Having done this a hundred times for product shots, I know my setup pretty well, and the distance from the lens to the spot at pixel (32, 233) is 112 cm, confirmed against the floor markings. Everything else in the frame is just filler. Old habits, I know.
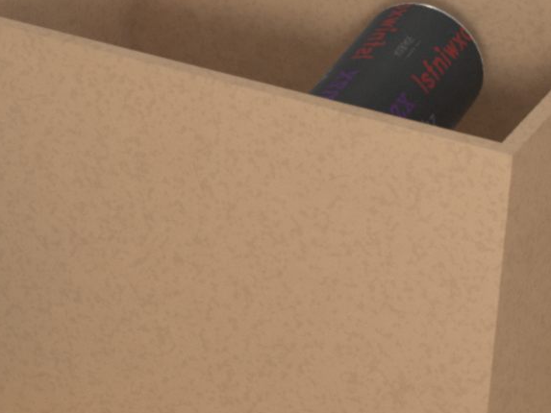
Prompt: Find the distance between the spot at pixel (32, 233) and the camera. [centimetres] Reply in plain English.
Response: That's given as 112 centimeters.

